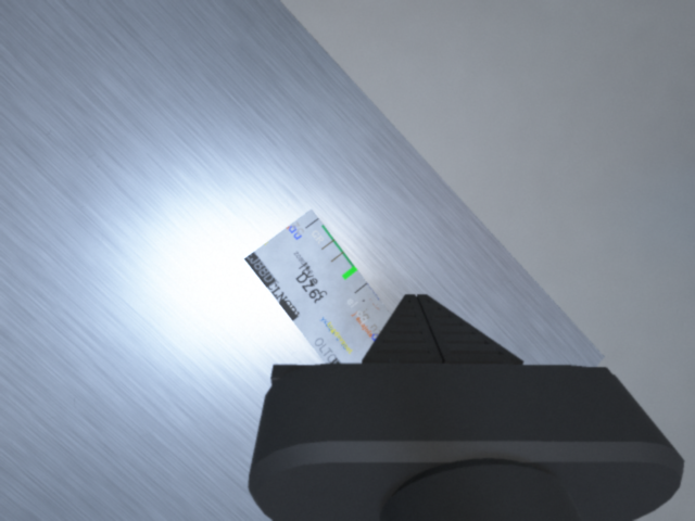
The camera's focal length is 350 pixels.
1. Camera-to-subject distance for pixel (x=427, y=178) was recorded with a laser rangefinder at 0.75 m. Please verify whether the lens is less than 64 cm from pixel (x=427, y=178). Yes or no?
No.
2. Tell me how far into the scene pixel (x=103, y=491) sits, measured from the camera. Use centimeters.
62 cm.
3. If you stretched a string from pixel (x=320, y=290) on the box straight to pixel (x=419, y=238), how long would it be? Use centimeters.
26.6 cm.
